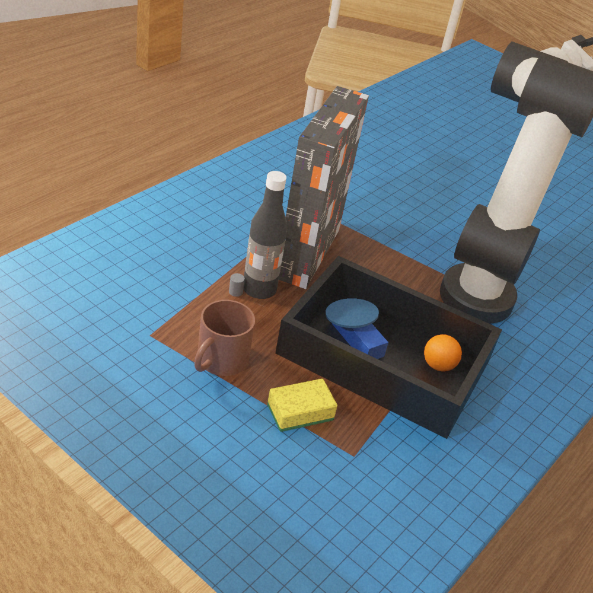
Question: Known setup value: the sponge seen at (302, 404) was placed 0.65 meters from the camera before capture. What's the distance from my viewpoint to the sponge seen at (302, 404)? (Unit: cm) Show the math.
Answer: Depth = 65.0 cm (from the question)
There's nothing to calculate: the depth is 65.0 cm.
